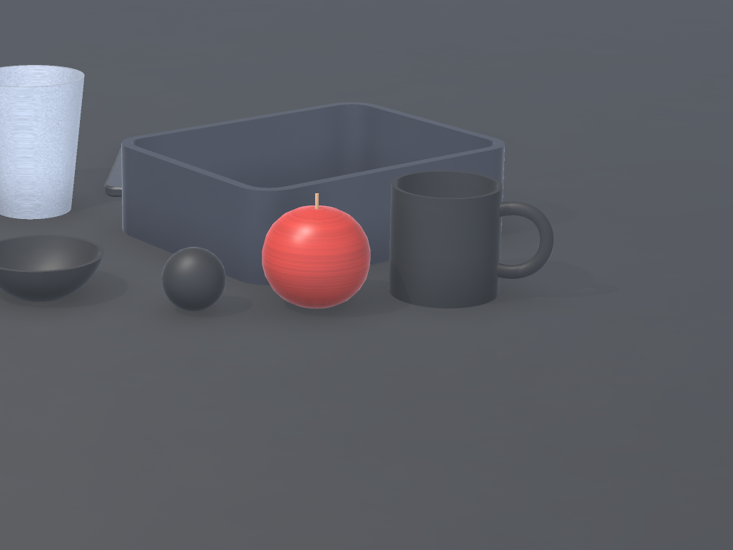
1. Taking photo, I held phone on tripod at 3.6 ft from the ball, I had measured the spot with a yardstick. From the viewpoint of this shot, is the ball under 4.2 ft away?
Yep.
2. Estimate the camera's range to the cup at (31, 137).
That's 4.2 ft.
